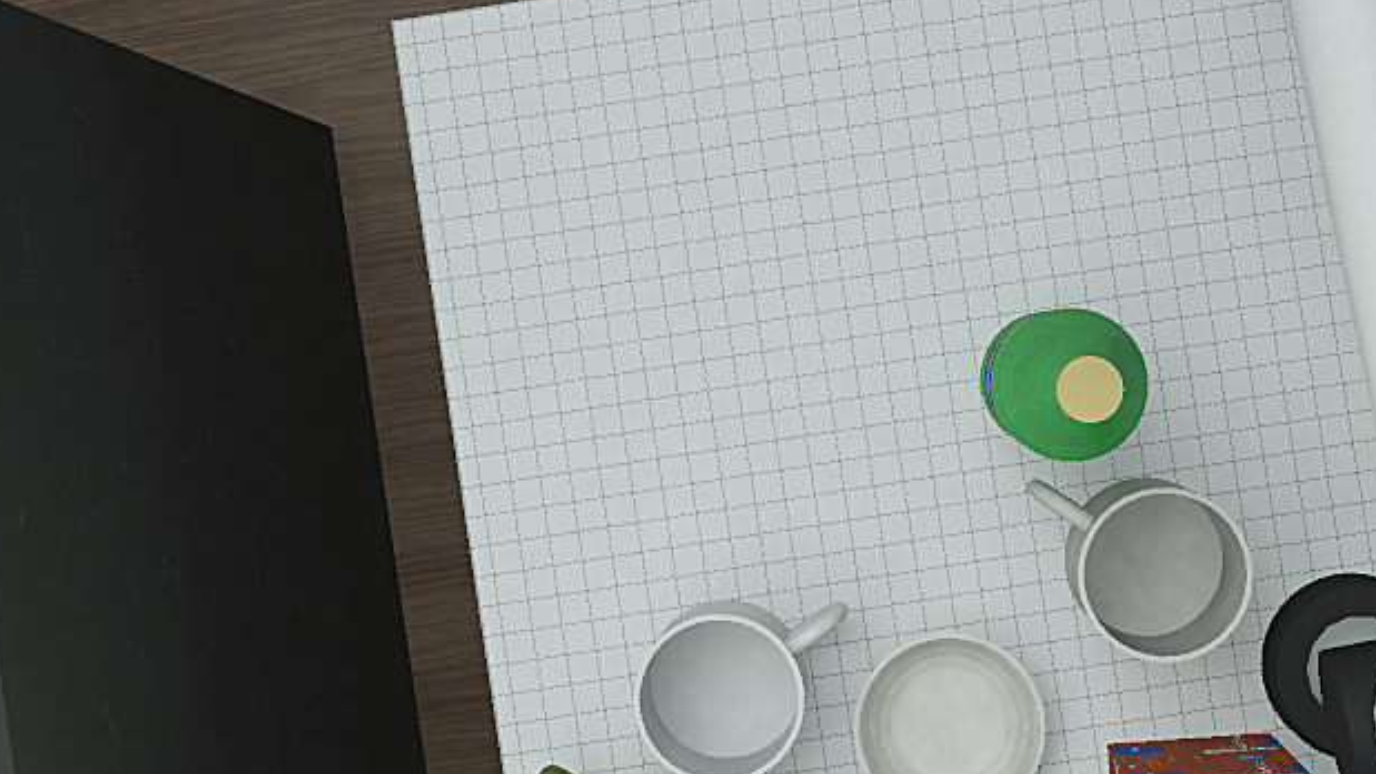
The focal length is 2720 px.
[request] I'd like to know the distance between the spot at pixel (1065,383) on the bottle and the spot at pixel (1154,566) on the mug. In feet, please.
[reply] about 1.1 ft
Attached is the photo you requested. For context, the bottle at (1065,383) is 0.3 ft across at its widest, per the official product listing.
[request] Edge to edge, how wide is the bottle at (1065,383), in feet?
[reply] 0.3 ft
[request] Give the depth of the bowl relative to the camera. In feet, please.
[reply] about 5.4 ft
